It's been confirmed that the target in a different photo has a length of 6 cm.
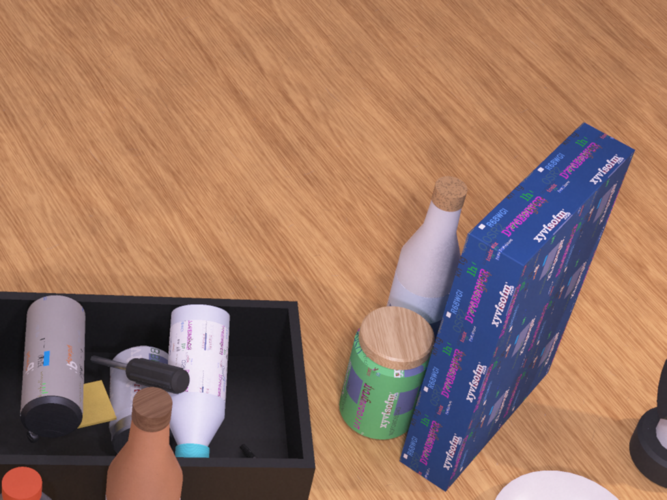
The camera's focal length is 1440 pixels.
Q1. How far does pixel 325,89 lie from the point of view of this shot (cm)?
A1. 176.8

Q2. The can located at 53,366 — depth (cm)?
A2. 125.6

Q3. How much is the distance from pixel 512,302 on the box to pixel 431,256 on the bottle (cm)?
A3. 18

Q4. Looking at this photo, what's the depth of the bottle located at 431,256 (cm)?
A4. 134.8

